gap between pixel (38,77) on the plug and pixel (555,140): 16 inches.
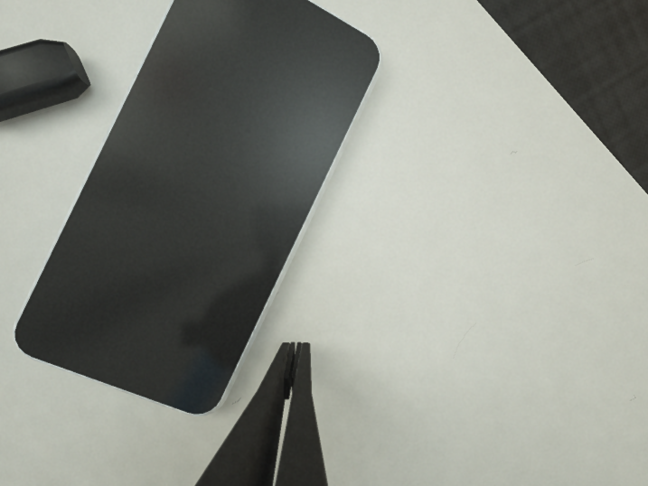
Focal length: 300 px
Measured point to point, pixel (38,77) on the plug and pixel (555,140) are 16 inches apart.
